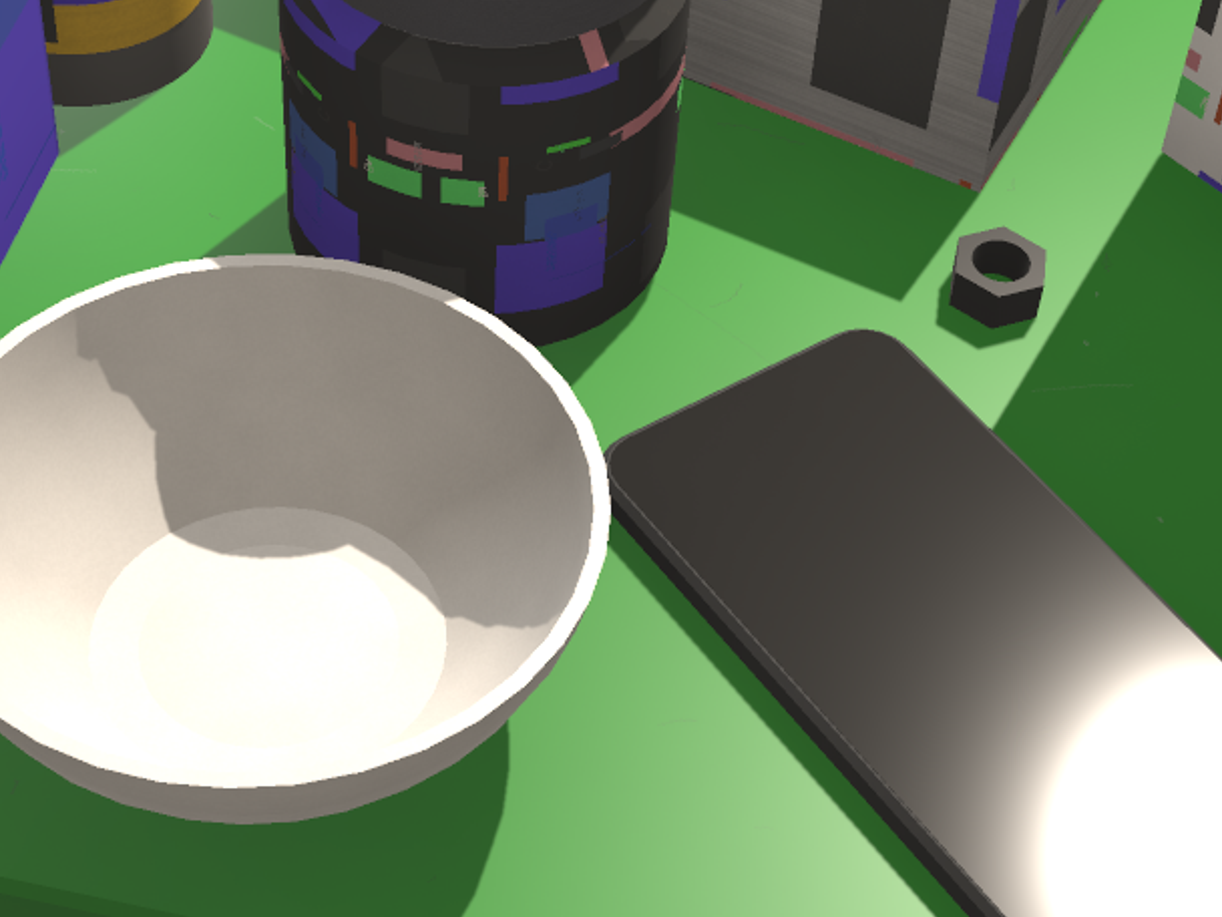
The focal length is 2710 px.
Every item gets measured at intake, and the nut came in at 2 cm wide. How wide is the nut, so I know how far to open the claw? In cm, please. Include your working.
Physical size ~ 2.0 cm (from the question)
There's nothing to calculate: the width is 2.0 cm.
